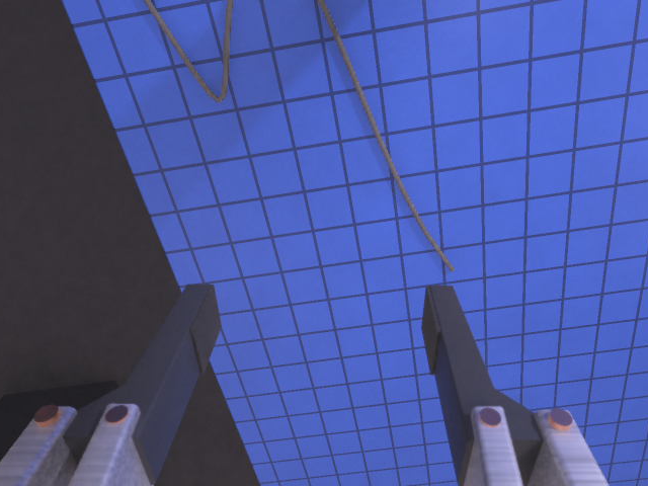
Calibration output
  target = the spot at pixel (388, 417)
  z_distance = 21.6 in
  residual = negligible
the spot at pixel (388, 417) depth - 21.6 in.
